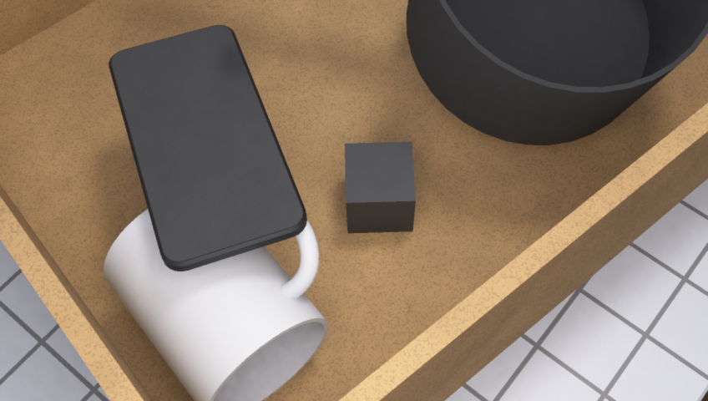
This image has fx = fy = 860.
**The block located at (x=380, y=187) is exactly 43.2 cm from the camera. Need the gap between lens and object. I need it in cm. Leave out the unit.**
43.2

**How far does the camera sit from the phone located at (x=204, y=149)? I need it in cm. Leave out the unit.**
38.9

